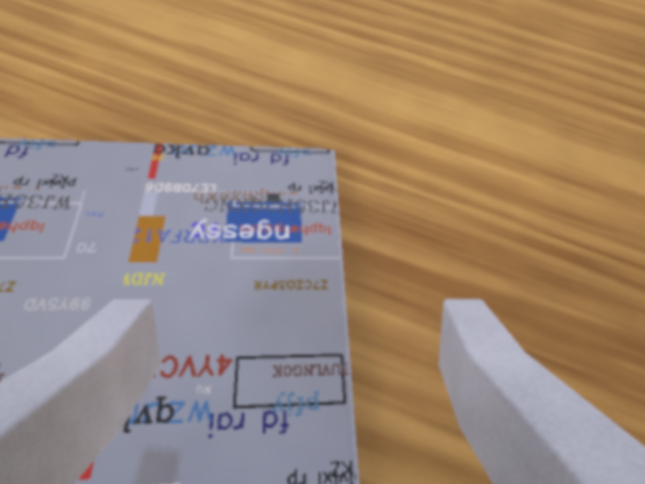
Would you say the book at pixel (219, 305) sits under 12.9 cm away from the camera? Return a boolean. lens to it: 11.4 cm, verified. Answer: True
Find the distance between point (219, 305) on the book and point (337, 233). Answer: Approx. 3.8 cm.
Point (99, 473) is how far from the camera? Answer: Approx. 9.4 cm.
